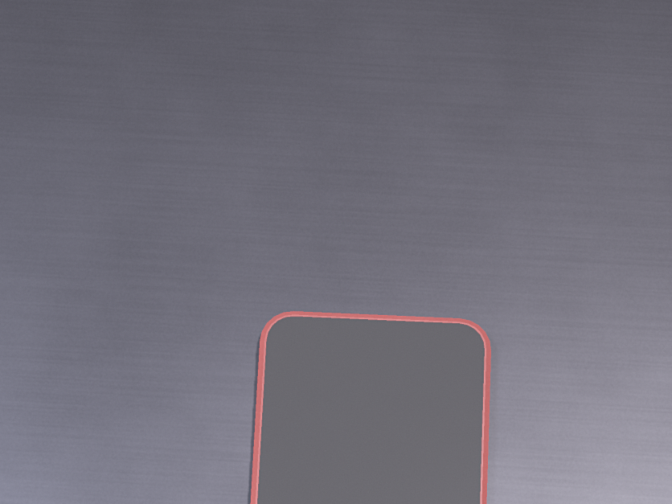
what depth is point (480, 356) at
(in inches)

29.9in

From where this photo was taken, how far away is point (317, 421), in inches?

29.6in

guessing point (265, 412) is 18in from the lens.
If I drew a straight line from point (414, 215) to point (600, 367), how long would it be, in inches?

2.9in

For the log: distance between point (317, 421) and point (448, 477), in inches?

1.7in

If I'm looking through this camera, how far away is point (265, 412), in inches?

29.7in

